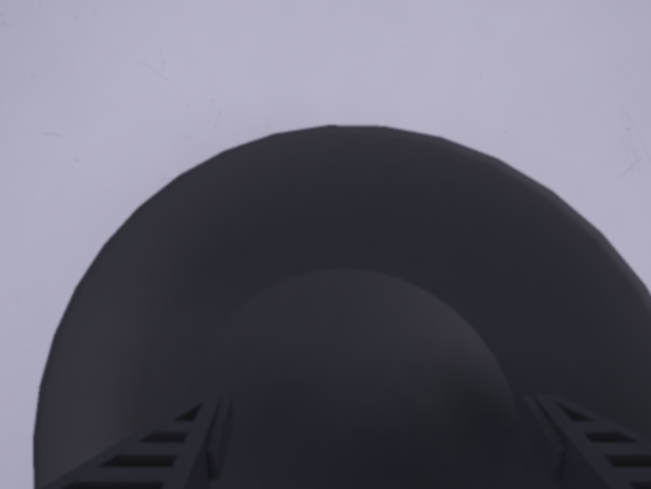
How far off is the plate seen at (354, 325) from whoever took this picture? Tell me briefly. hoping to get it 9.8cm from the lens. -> The plate seen at (354, 325) is at a depth of 17.7cm.
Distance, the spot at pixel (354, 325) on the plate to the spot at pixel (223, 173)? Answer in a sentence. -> In the real scene, the spot at pixel (354, 325) on the plate and the spot at pixel (223, 173) are separated by 6.4cm, point to point.
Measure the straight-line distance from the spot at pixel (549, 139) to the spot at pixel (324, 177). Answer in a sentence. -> Measured point to point, the spot at pixel (549, 139) and the spot at pixel (324, 177) are 7.2cm apart.
